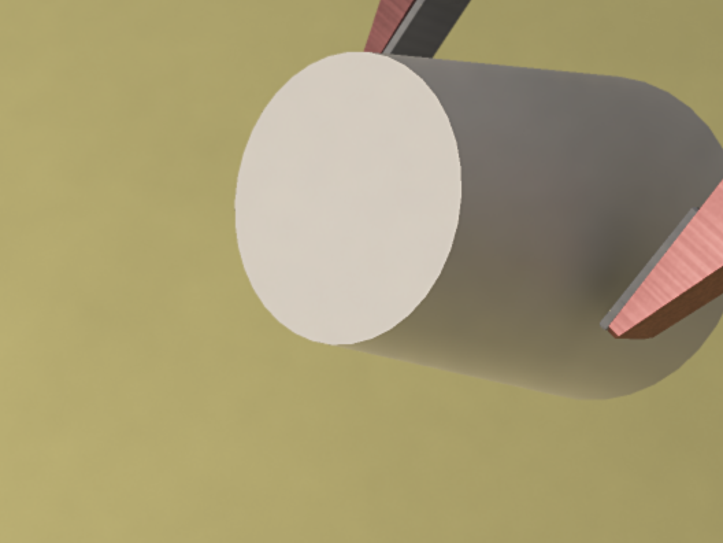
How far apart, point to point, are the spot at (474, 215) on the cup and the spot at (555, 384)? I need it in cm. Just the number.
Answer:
6.3
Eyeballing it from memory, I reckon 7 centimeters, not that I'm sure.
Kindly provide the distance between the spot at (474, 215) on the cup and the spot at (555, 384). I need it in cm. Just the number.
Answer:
6.3
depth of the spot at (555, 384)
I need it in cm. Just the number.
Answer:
25
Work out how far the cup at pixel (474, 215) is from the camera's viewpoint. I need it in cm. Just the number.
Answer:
19.8
